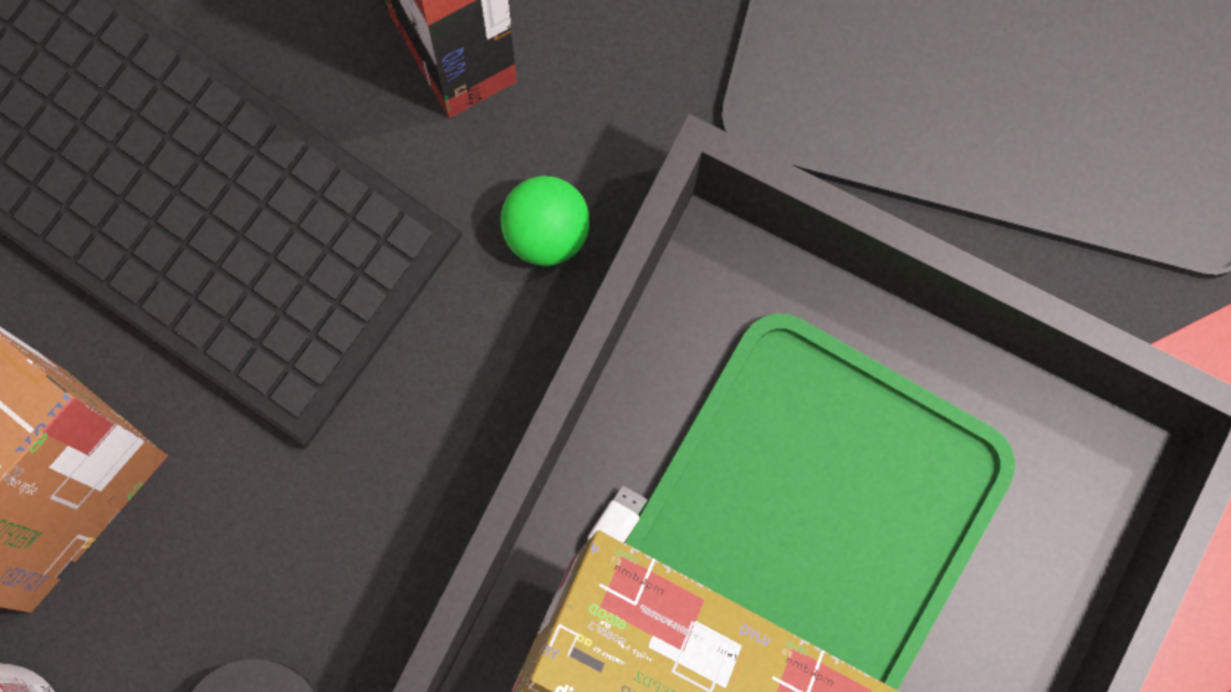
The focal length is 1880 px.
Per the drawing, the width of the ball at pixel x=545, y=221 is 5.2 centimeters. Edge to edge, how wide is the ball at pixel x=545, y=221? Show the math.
Actual size ≈ 5.2 cm (from the question)
So the width is 5.2 cm.
